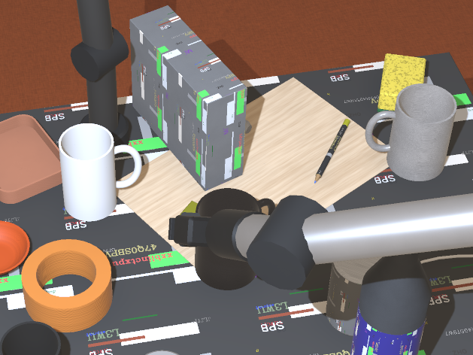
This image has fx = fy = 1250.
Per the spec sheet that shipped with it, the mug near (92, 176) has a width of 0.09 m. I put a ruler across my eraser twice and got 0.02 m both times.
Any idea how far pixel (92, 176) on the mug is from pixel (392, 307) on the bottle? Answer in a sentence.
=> Measured point to point, pixel (92, 176) on the mug and pixel (392, 307) on the bottle are 0.38 m apart.
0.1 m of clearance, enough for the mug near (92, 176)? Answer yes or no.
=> yes
